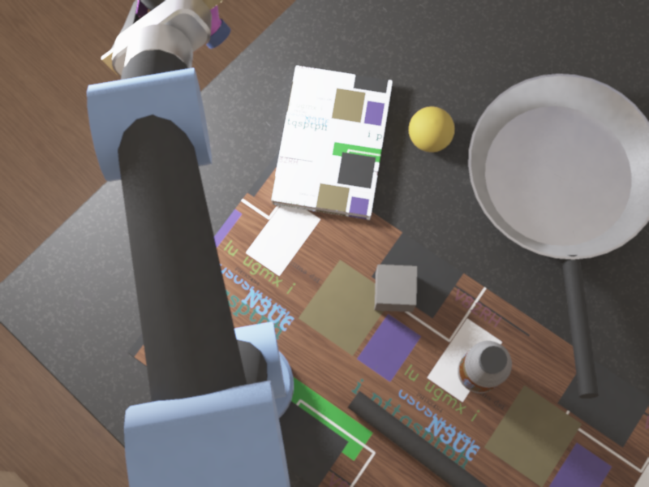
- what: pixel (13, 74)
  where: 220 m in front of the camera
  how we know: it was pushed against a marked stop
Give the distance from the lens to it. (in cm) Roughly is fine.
220 m can't be right. It looks like about 220 cm.
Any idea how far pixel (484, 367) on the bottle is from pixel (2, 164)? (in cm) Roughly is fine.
138 cm
